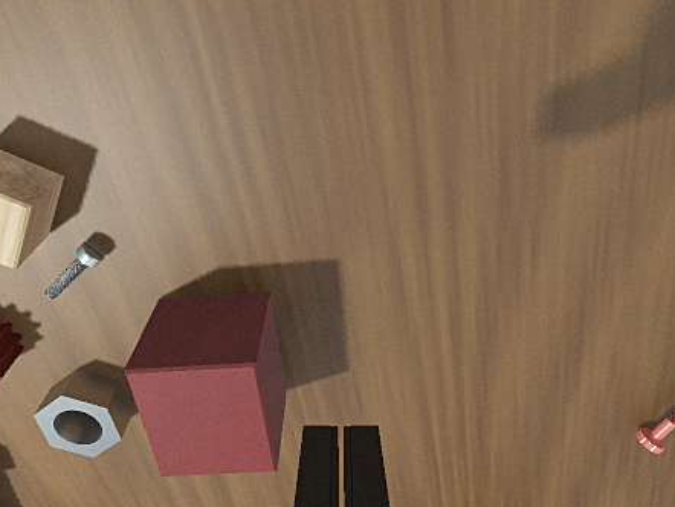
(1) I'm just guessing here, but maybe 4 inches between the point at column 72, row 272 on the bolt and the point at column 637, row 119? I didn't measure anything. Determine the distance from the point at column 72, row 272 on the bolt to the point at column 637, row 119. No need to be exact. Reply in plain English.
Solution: Straight-line distance, the point at column 72, row 272 on the bolt to the point at column 637, row 119: 8 inches.
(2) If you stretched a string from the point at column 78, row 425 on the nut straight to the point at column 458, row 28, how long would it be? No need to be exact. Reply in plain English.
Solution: Measured in 3D, the distance from the point at column 78, row 425 on the nut to the point at column 458, row 28 is 9 inches.
